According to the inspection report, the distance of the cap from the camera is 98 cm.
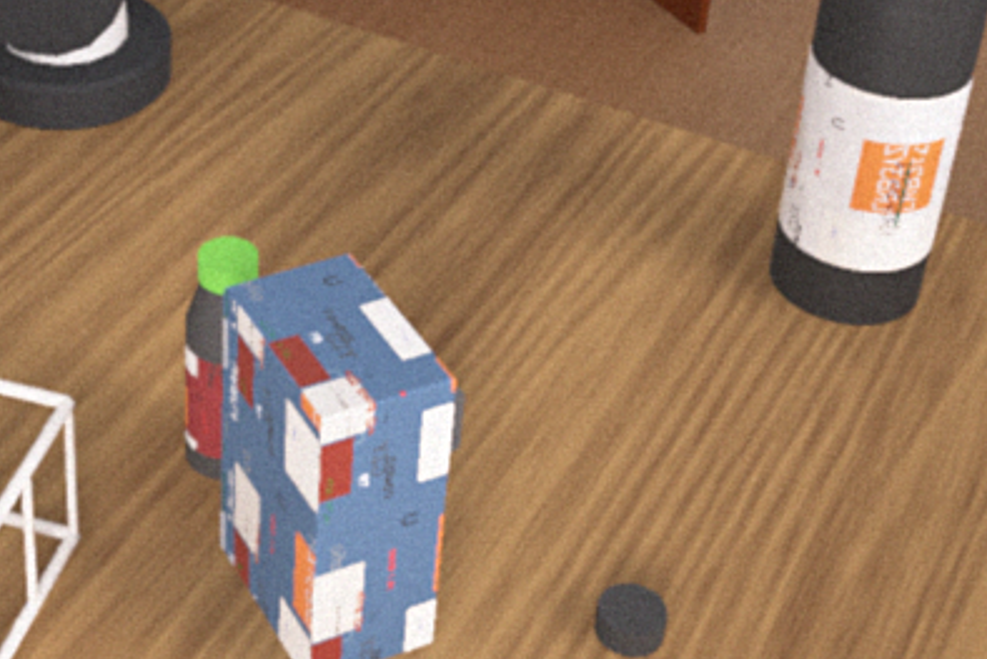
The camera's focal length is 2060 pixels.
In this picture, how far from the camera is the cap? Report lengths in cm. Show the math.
Depth = 98.0 cm (your figure)
So the depth is 98.0 cm.
